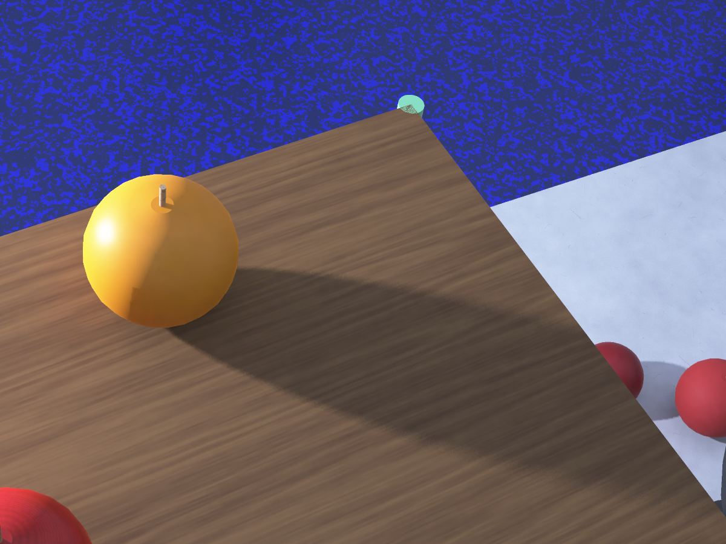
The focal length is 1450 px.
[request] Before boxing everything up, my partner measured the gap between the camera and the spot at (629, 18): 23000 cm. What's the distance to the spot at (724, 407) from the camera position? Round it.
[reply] 115 cm
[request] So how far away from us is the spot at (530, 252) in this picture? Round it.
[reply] 129 cm
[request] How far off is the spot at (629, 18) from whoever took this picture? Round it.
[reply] I think there's been a mix-up: it looks like 289 cm, not 23000 cm.
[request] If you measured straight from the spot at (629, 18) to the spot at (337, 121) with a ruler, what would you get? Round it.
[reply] 68 cm
